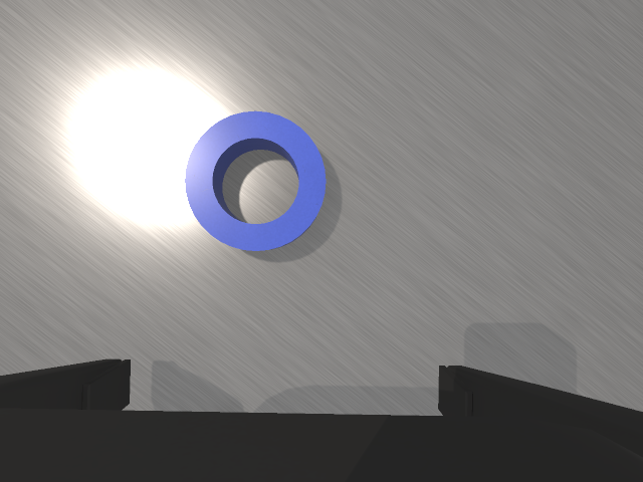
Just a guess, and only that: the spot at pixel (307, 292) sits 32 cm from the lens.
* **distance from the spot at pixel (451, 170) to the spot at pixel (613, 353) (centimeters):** 10.5
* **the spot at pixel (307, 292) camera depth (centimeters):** 17.5
